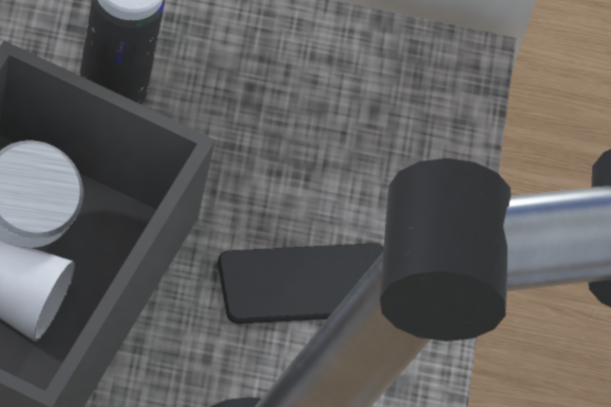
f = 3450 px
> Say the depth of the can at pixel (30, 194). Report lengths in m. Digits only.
2.84
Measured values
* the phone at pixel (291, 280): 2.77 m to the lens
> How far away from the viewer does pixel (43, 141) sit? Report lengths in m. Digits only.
2.79
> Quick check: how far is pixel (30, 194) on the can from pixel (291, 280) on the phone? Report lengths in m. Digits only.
0.24
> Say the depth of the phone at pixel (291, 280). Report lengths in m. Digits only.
2.77
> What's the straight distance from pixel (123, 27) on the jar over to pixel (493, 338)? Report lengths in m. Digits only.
0.99
